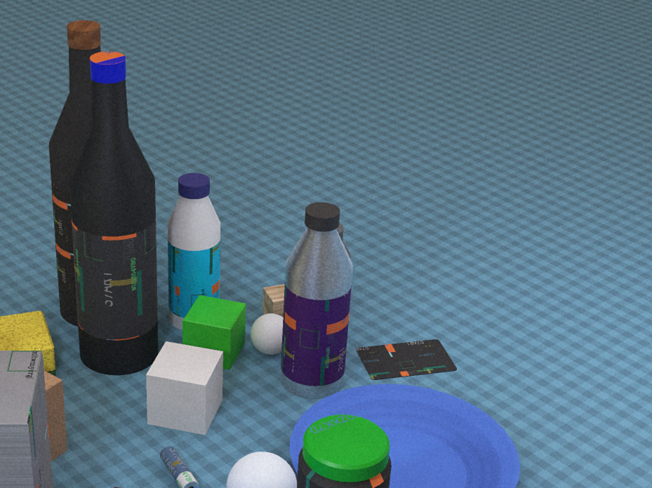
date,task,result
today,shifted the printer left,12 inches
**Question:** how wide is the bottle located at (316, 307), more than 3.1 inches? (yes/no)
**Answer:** no

